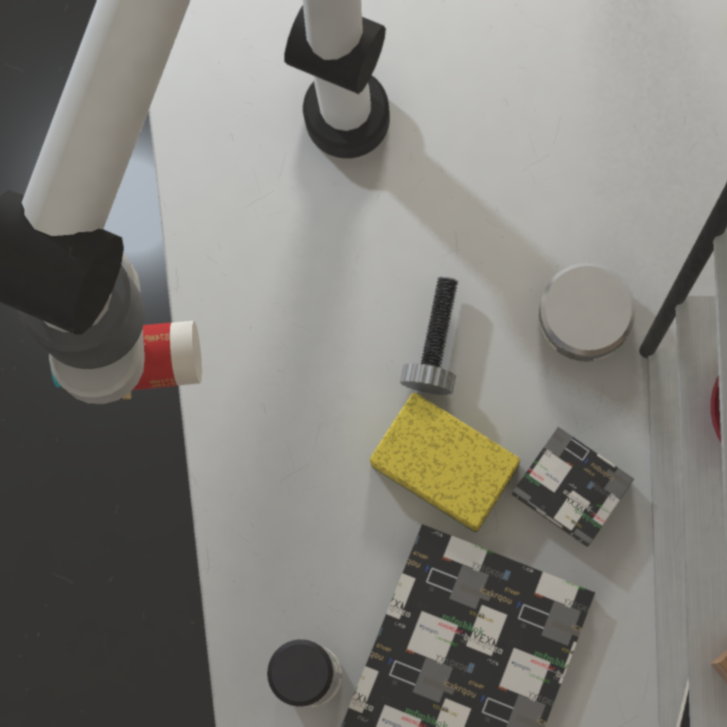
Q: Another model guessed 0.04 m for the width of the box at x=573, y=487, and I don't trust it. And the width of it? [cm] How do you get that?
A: Distance from the camera: about 149.9 cm
Endpoints: (534, 460), (611, 513)
Apparent span = sqrt((611 - 534)^2 + (513 - 460)^2) = 93 px
Focal length: about 1710 px
Physical span = distance from the camera * apparent span / focal length = 149.9 * 93 / 1710 = 8.2 cm
